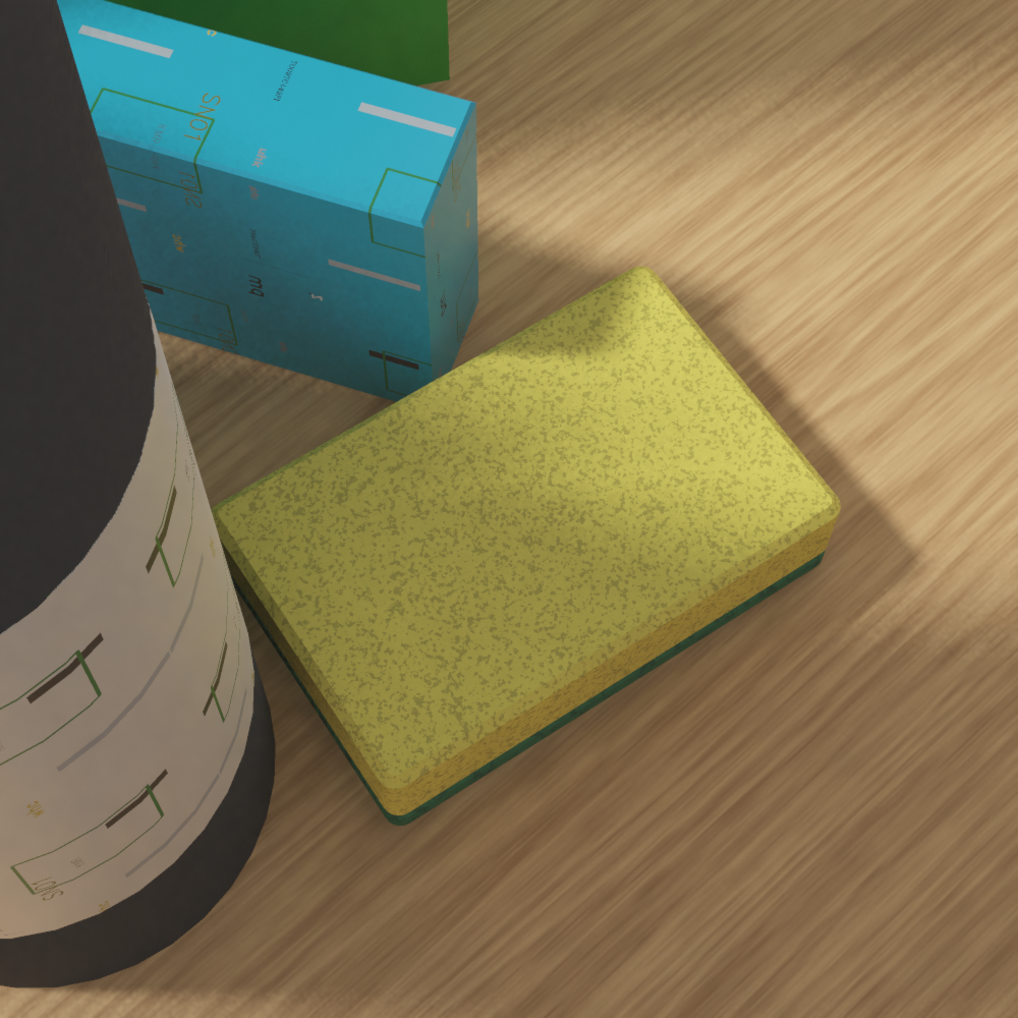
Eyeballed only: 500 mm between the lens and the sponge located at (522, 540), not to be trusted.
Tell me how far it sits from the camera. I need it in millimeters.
386
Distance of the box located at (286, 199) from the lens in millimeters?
370
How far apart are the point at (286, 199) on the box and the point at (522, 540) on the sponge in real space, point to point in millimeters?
80
